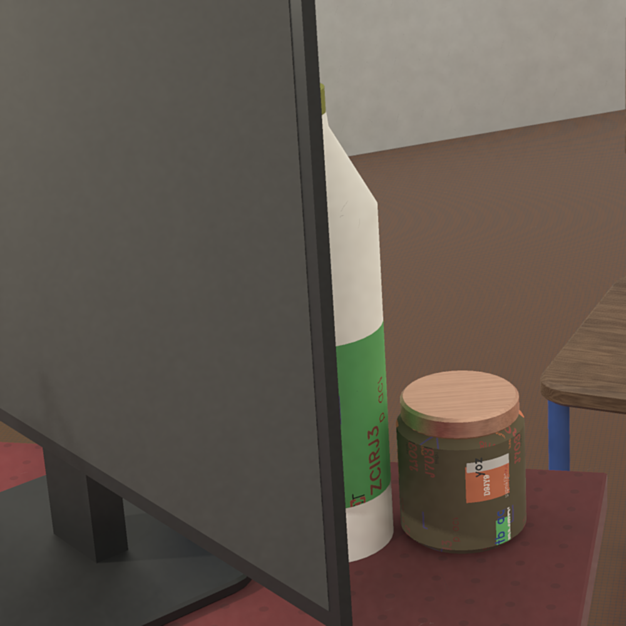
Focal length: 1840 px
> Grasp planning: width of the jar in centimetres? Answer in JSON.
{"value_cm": 8.3}
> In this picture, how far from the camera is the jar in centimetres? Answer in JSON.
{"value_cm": 117.6}
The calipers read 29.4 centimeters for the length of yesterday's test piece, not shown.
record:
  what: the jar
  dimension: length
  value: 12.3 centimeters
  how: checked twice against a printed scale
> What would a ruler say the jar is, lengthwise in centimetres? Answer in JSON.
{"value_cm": 12.3}
